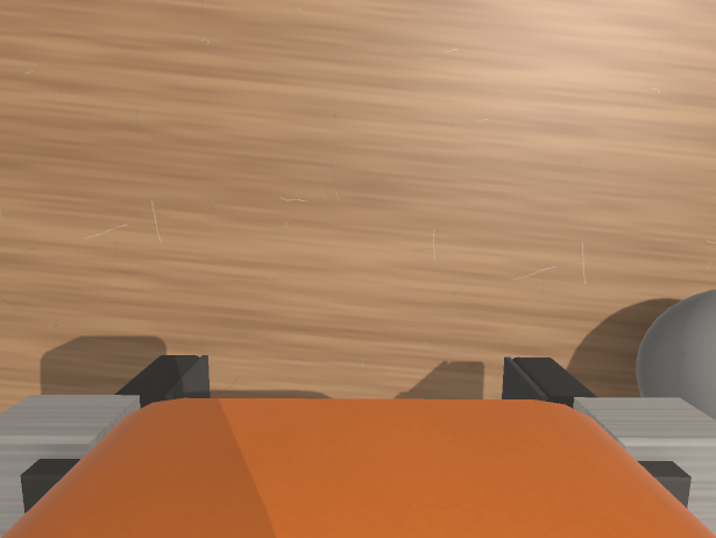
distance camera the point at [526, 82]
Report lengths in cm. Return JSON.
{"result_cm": 16.1}
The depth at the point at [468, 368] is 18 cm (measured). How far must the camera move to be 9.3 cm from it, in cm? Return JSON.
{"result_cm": 8.7}
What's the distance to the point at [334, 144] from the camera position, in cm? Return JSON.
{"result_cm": 16.7}
